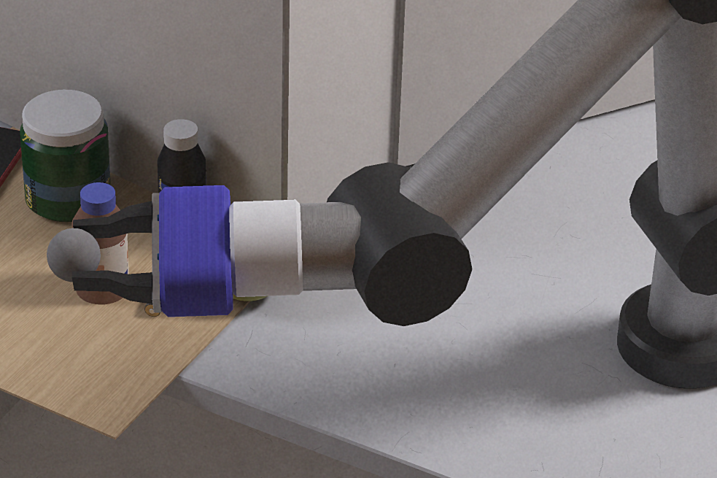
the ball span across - 0.04 meters
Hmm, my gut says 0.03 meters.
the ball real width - 0.04 meters
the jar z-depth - 2.11 meters
